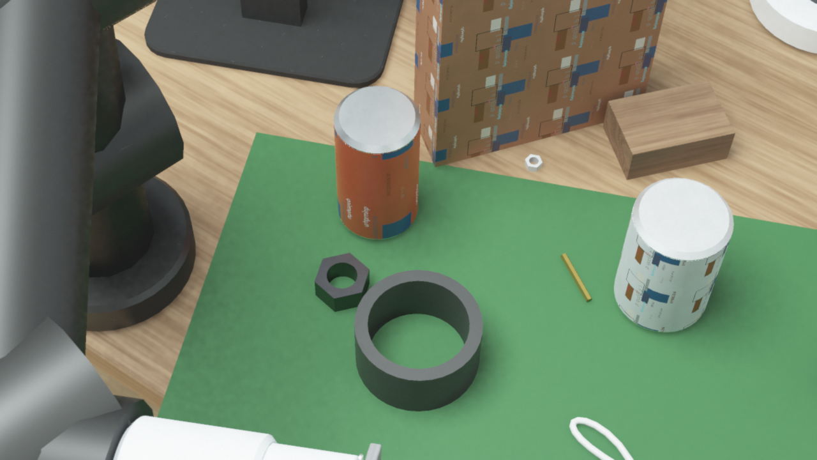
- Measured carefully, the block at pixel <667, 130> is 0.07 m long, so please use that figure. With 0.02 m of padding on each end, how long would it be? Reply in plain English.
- It works out to 0.11 m.
